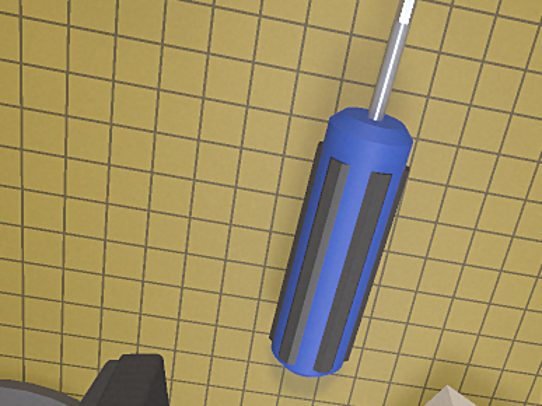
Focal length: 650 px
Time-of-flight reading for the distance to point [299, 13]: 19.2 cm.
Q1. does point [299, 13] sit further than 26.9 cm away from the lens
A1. no

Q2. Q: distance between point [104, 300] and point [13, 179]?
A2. roughly 5 cm

